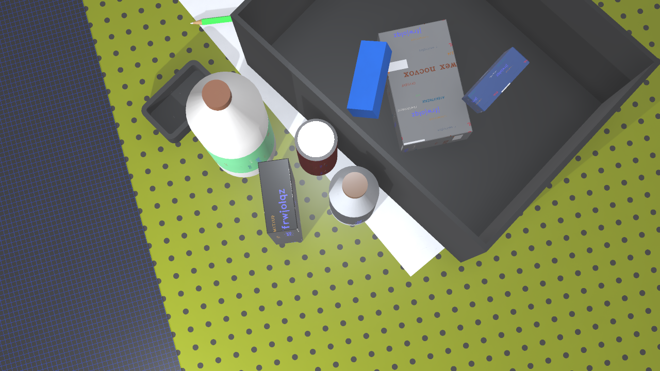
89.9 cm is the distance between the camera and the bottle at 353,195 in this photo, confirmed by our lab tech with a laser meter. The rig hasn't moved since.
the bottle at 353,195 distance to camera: 89.9 cm
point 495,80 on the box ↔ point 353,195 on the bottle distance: 19.2 cm
